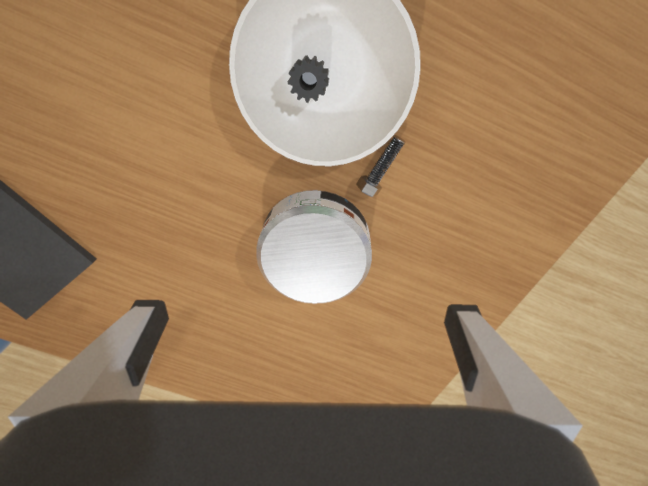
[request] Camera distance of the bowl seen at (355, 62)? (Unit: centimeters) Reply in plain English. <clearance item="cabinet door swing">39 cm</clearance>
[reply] 26.4 cm.
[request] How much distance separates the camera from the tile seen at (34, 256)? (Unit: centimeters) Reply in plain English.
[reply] 34.4 cm from the camera.
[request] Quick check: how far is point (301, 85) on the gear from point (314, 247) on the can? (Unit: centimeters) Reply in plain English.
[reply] I get 10.8 cm.
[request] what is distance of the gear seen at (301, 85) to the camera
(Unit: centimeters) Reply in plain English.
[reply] Estimated at 25.7 cm.
